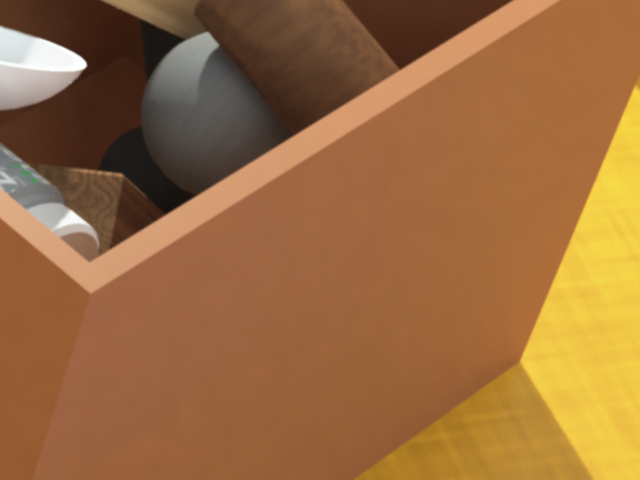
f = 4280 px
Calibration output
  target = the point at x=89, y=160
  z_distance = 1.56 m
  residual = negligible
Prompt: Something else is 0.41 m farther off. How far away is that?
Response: 1.97 m

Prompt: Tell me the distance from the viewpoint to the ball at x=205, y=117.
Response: 1.41 m

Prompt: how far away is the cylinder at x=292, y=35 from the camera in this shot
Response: 1.38 m

